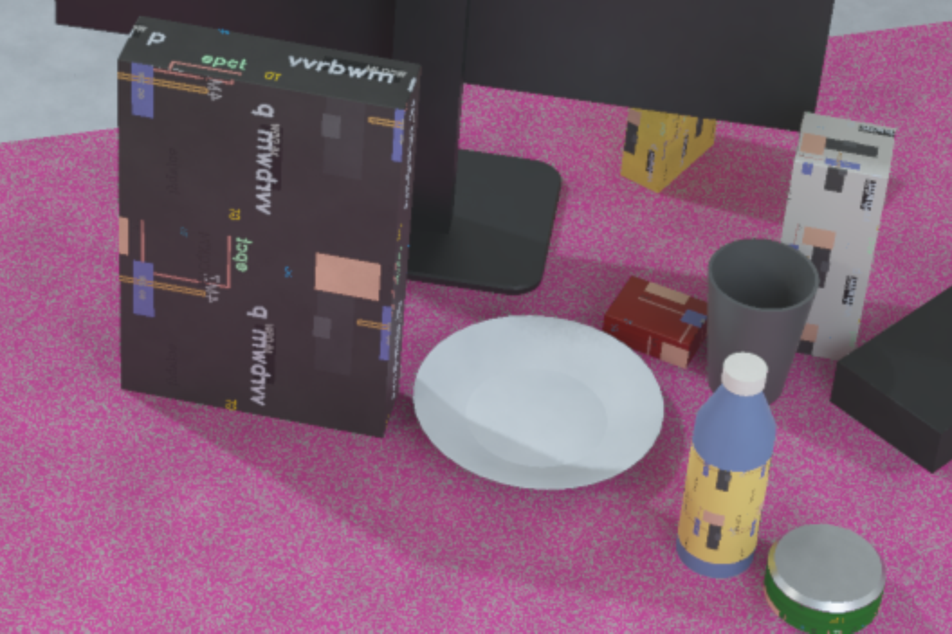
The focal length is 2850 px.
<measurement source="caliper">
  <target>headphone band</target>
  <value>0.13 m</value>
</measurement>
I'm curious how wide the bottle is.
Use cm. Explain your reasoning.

Distance ~ 201.0 cm
Opposite edges: (689, 458), (769, 472)
Apparent size = sqrt((769 - 689)**2 + (472 - 458)**2) = 81 px
Real size = distance * apparent size / focal length = 201.0 * 81 / 2850 = 5.7 cm
